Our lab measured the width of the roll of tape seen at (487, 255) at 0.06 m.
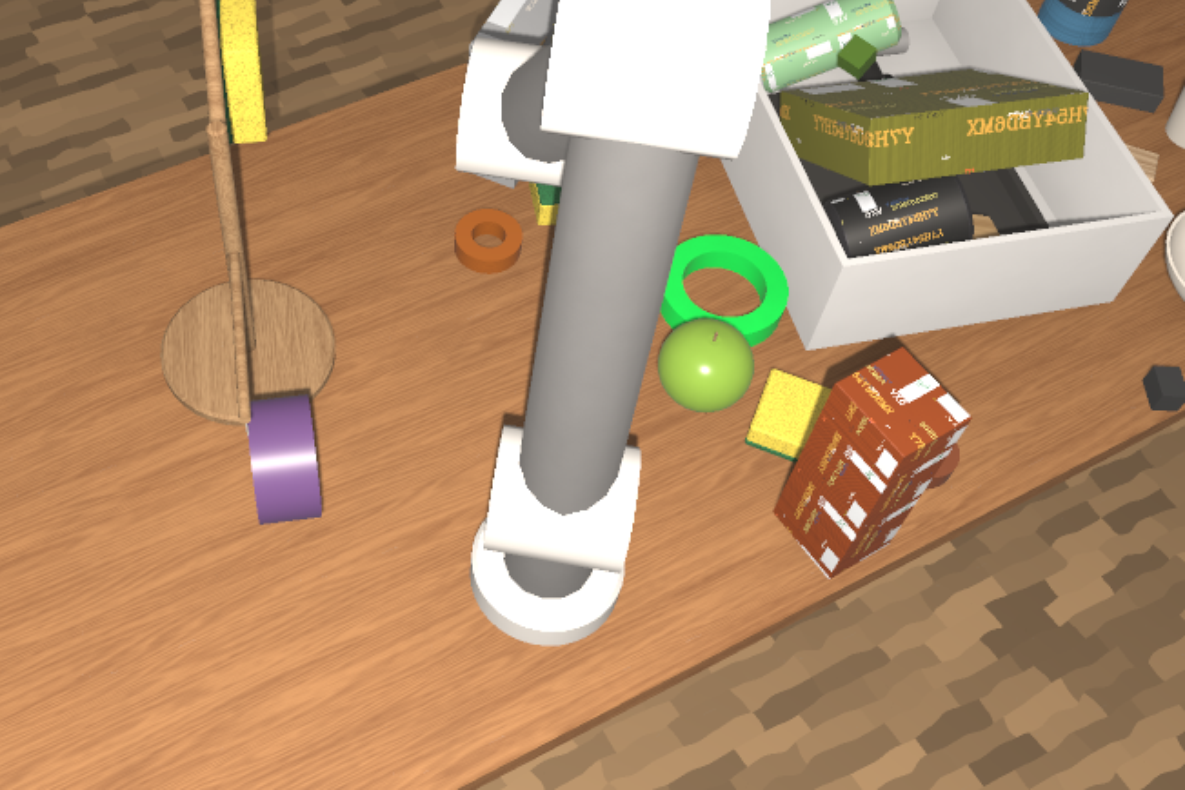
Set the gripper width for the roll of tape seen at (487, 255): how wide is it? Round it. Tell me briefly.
The true width of the roll of tape seen at (487, 255) is 0.06 m.

